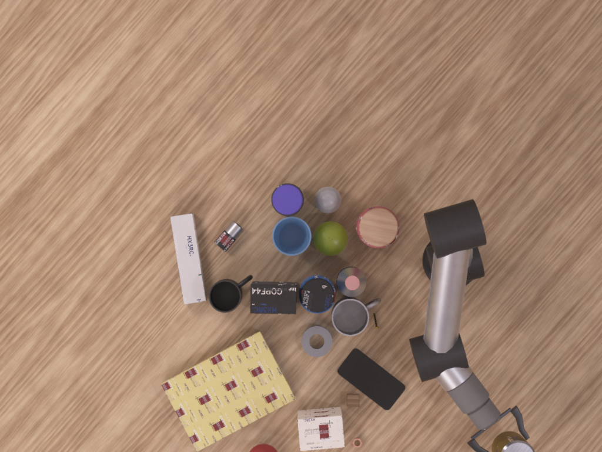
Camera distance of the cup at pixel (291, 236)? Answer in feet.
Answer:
12.3 feet
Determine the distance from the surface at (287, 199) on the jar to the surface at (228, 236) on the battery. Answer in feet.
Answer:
0.6 feet
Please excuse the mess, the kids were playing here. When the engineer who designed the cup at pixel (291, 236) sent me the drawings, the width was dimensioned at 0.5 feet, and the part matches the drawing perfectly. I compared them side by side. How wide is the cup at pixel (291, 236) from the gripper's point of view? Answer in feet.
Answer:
0.5 feet
